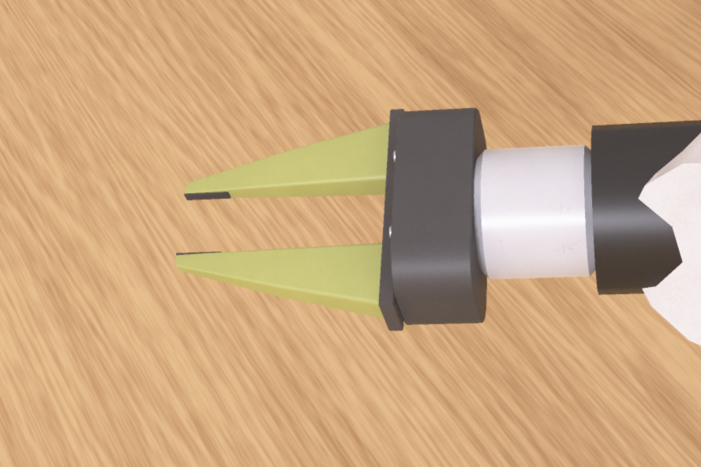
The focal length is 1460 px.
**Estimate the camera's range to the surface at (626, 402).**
About 74.5 cm.

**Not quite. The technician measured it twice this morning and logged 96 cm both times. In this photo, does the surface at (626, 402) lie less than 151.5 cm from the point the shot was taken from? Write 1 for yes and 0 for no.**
1

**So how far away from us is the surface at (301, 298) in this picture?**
About 74.4 cm.

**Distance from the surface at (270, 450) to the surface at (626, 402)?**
About 23.6 cm.

